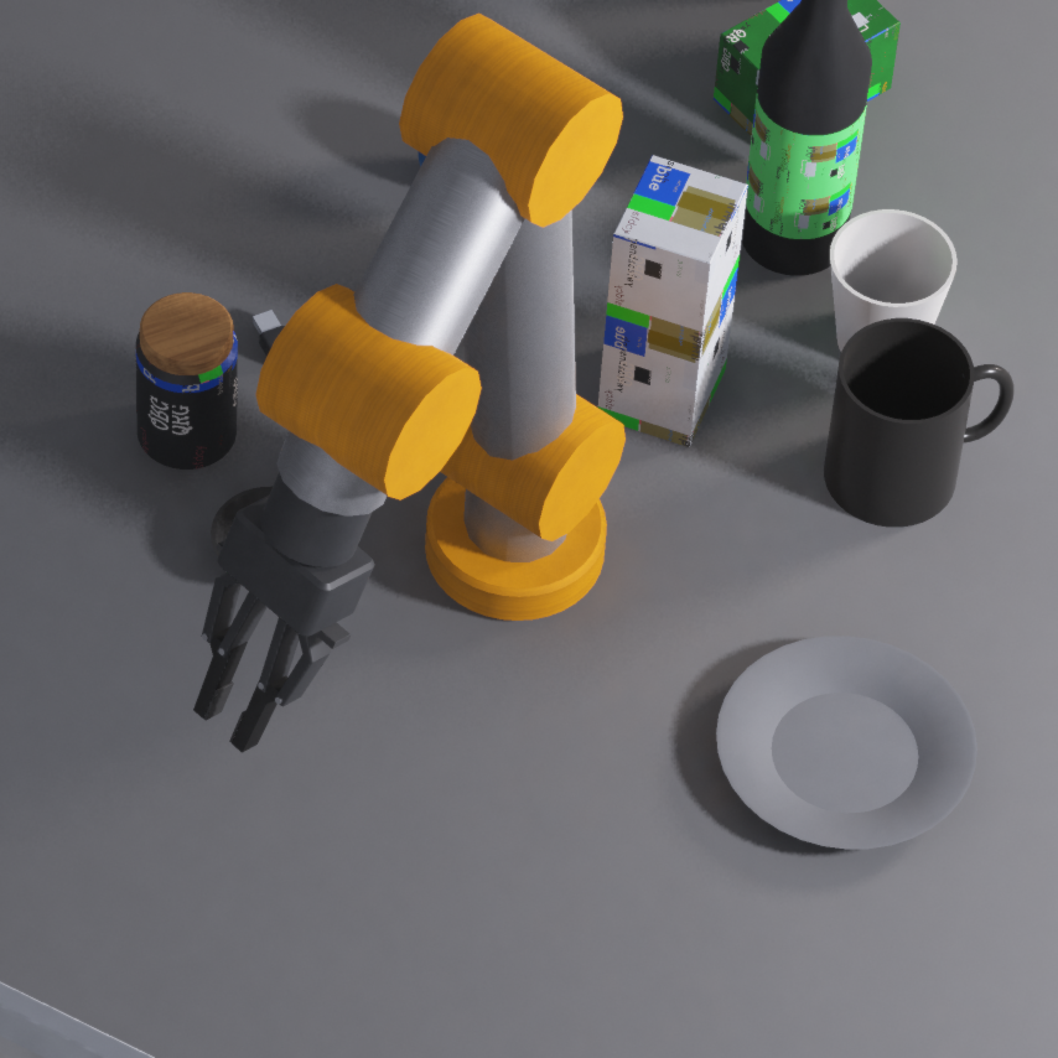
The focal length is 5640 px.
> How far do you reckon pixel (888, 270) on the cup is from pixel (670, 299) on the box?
0.8 ft
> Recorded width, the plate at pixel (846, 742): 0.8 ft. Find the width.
0.8 ft
